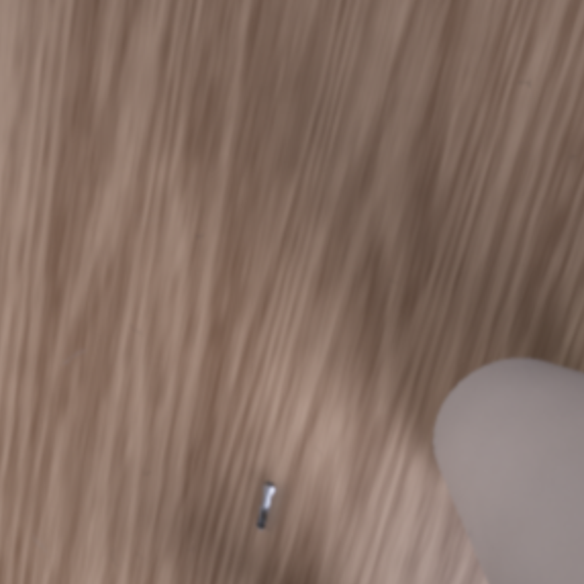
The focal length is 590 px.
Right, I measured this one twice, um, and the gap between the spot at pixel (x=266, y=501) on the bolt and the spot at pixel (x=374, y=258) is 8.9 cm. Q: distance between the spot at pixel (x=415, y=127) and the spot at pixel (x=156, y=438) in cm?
About 12.9 cm
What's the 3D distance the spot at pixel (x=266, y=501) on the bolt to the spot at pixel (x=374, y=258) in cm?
8.9 cm
